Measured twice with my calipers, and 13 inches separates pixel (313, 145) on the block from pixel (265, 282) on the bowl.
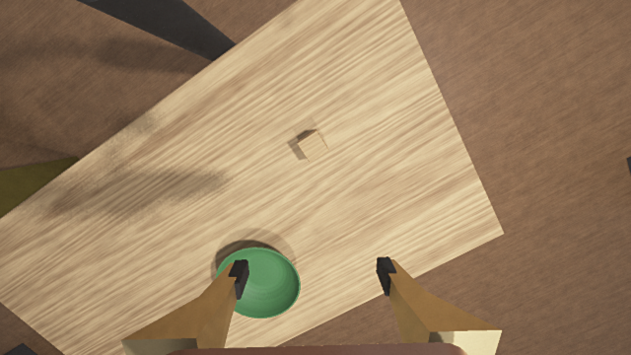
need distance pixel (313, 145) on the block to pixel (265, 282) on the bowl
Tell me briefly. It comes to 13 inches.
